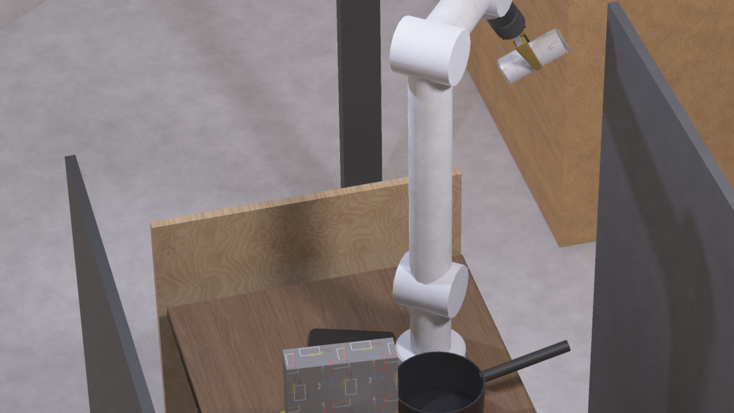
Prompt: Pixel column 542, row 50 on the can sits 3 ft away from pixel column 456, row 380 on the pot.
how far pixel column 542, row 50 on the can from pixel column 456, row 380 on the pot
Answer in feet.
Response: Based on your figure, 3 ft.

